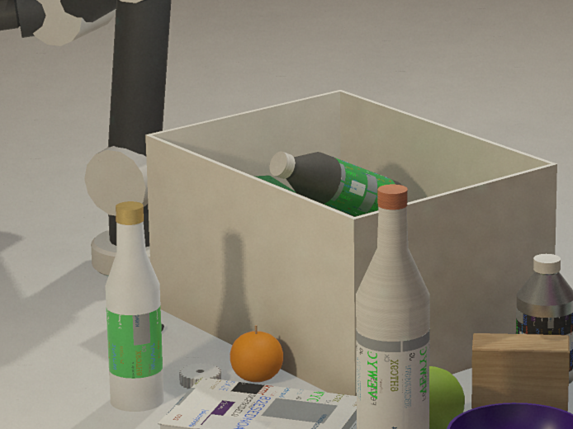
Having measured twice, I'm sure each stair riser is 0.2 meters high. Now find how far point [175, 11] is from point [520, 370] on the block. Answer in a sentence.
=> The segment joining point [520, 370] on the block and point [175, 11] has a length of 1.9 meters.
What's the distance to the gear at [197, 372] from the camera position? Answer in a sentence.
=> The distance from the camera to the gear at [197, 372] is 2.7 meters.
